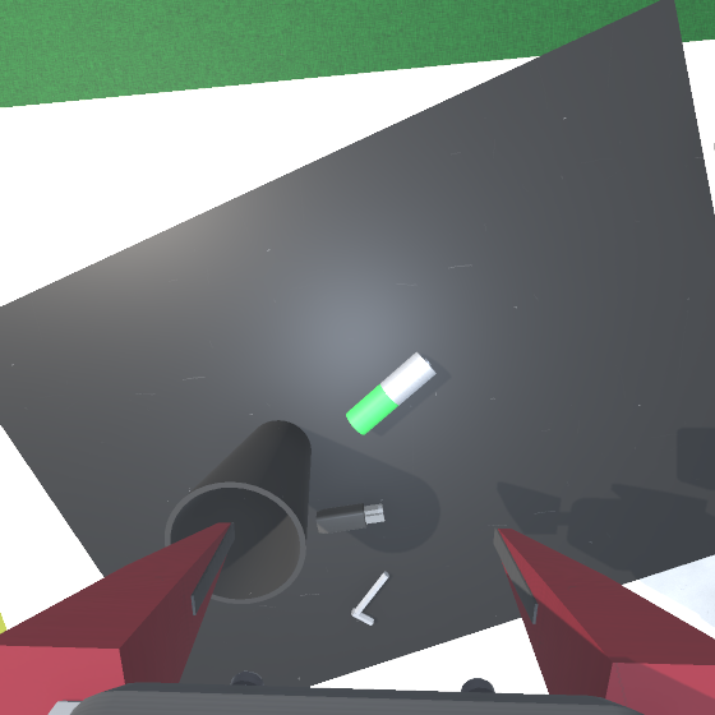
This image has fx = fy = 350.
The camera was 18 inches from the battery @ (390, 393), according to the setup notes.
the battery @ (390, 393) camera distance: 18 inches
